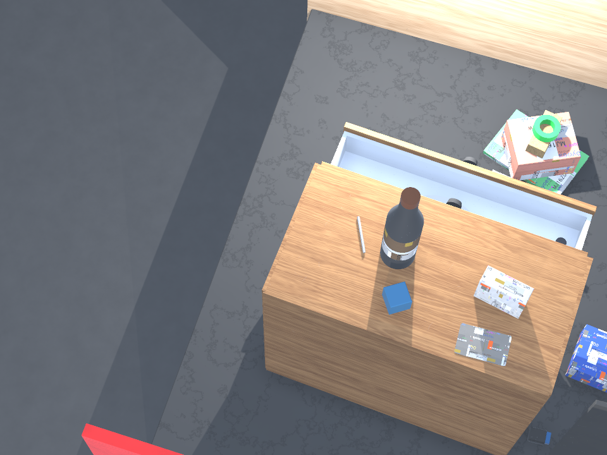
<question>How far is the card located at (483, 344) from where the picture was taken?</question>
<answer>~2.02 m</answer>
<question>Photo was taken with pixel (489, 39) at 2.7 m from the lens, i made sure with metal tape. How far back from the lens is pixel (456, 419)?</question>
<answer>~2.29 m</answer>
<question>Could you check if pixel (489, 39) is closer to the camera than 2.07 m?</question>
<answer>No</answer>
